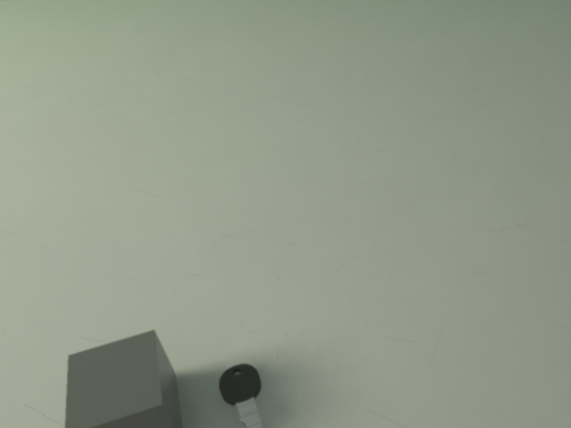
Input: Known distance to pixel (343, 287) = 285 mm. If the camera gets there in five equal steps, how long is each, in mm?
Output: Going by the figure you gave, it's 57 mm.
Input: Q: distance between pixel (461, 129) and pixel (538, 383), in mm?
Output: It comes to 210 mm.
